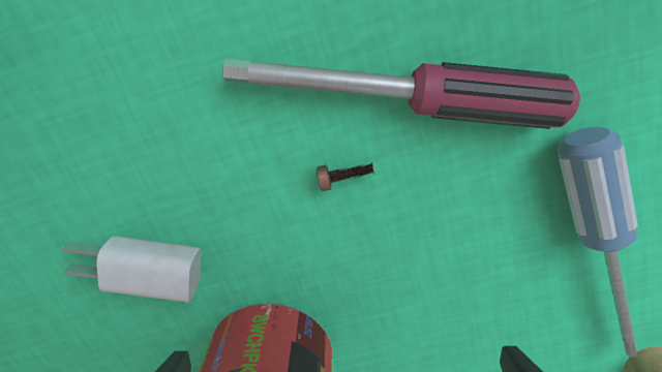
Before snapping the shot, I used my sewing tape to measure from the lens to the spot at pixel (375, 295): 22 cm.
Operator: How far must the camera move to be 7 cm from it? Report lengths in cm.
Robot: 15 cm.
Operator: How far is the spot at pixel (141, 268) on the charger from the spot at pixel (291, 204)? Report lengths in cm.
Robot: 7.4 cm.
